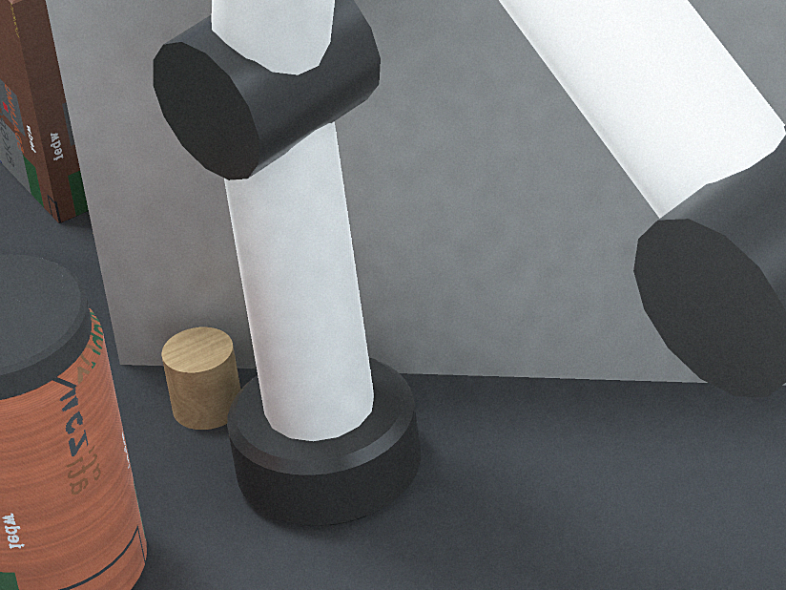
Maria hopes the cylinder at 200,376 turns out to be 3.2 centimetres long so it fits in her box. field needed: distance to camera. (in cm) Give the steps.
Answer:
Actual span ≈ 4.3 cm
Opposite edges: (193, 329), (211, 428)
Apparent span = √((211 - 193)² + (428 - 329)²) = 101 px
Focal length ≈ 3170 px
Depth = focal length · actual span / apparent span = 3170 · 4.3 / 101 = 135.0 cm
